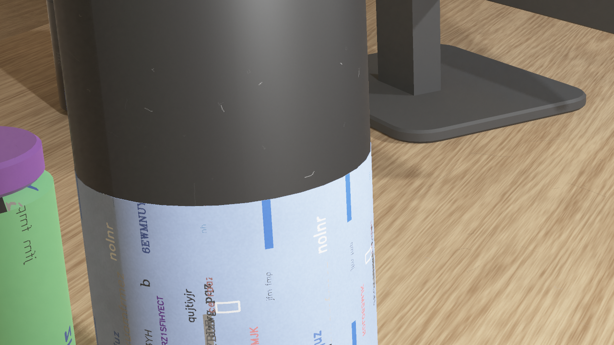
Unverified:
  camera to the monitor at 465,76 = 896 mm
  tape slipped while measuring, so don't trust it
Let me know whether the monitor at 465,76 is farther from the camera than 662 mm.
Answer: Yes
